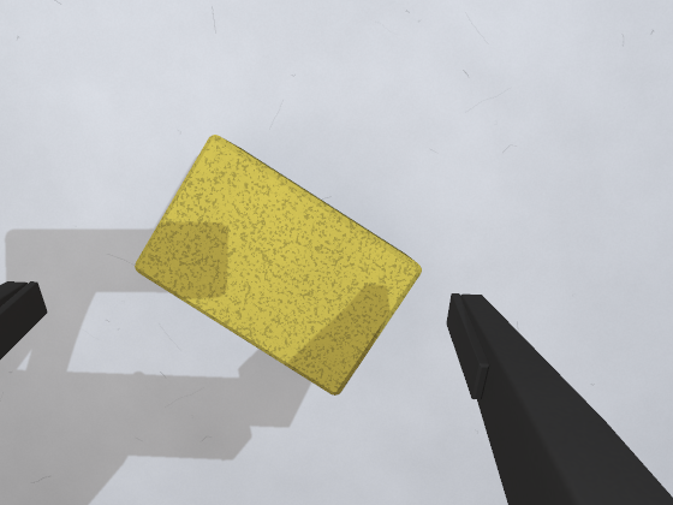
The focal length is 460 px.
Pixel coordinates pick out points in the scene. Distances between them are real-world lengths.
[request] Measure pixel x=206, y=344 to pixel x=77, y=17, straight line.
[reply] 5.8 inches
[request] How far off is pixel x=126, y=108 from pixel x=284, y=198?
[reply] 3.5 inches
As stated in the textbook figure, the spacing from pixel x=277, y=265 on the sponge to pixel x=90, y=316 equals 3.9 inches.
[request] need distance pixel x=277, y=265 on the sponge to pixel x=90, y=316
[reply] 3.9 inches
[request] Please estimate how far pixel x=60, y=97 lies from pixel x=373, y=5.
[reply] 5.3 inches
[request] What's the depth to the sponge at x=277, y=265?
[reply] 6.3 inches
